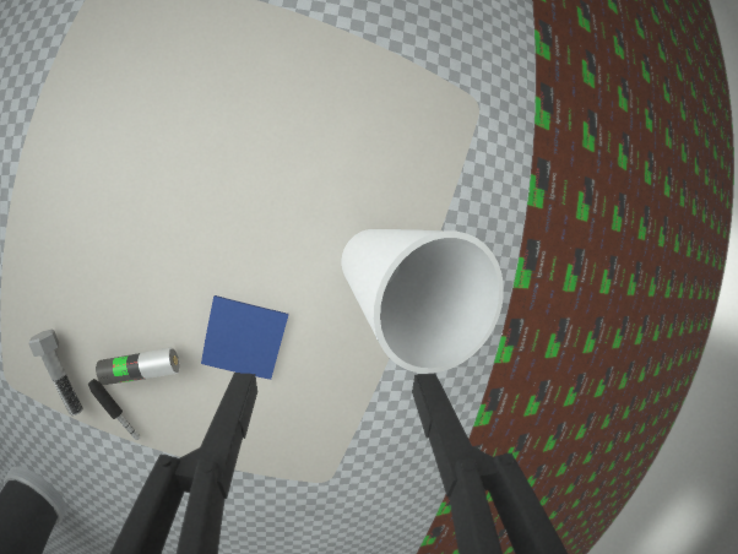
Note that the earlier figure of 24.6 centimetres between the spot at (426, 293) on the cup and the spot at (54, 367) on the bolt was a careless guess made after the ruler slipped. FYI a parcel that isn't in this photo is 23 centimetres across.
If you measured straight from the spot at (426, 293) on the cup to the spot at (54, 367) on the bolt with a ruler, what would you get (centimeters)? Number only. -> 30.2
